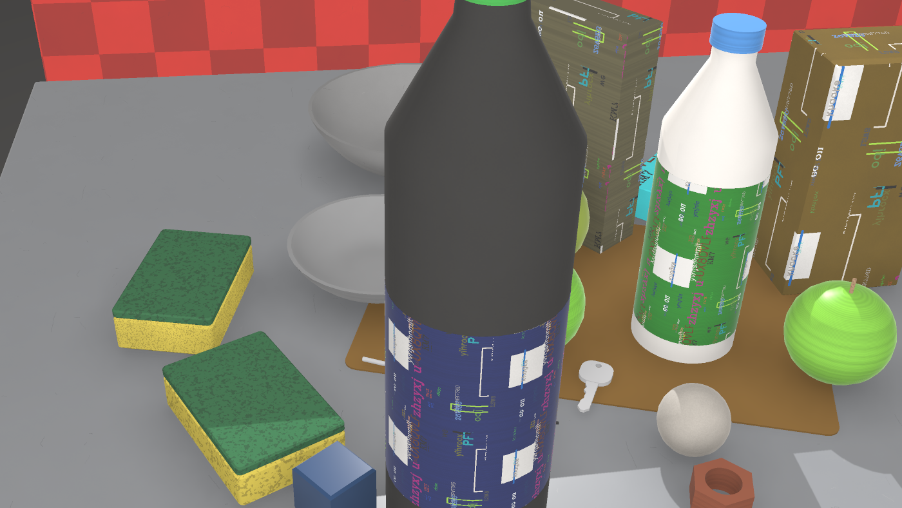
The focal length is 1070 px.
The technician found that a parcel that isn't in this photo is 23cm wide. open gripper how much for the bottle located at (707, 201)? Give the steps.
Distance from the camera ≈ 65.2 cm
Edges: (653, 175), (764, 199)
Span in pixels = √((764 − 653)² + (199 − 175)²) = 114 px
Real span = distance from the camera × span in pixels / focal length = 65.2 × 114 / 1070 = 6.9 cm
